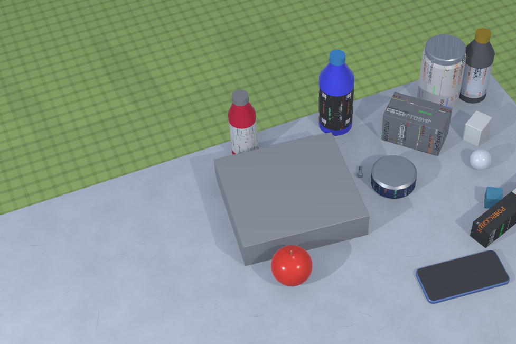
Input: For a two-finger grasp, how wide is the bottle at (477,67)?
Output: 0.05 metres
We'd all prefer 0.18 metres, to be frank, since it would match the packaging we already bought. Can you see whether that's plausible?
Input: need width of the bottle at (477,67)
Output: 0.05 metres
